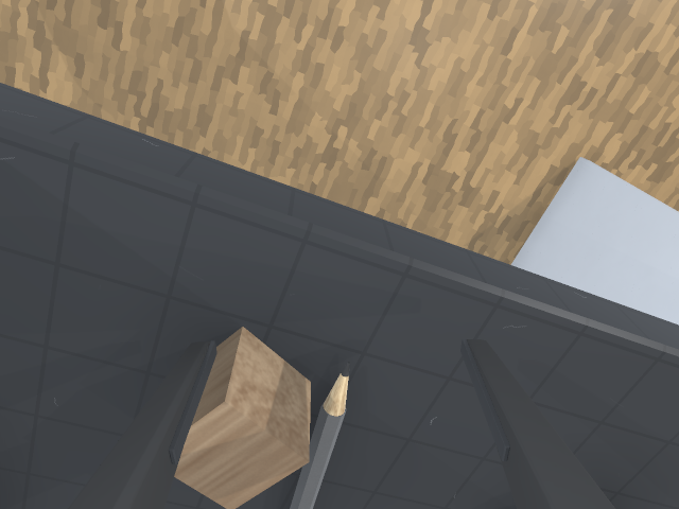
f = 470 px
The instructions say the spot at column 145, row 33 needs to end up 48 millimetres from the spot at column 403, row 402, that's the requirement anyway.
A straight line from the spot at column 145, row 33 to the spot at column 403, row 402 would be 678 millimetres long.
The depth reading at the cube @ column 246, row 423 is 137 millimetres.
